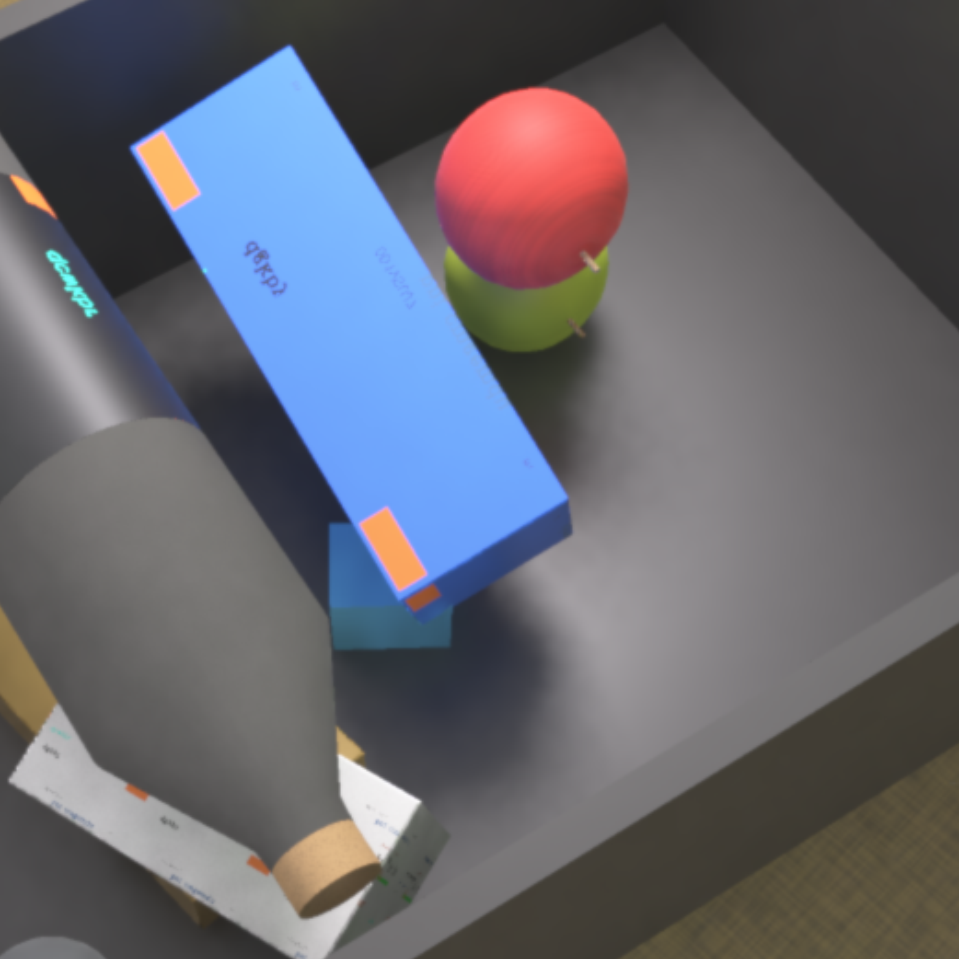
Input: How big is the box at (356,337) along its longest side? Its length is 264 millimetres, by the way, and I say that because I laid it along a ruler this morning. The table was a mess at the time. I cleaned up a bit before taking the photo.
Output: 264 millimetres
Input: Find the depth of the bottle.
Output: About 653 millimetres
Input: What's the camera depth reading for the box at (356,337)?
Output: About 791 millimetres
